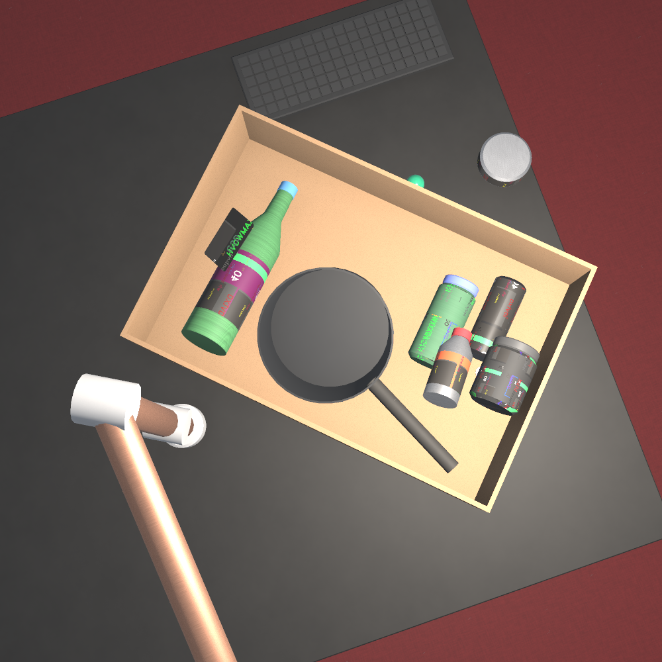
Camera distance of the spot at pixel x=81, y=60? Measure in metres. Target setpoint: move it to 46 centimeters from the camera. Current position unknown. 2.27
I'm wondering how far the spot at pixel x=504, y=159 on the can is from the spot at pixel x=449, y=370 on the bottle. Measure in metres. 0.38
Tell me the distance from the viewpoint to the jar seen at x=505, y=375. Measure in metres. 1.21
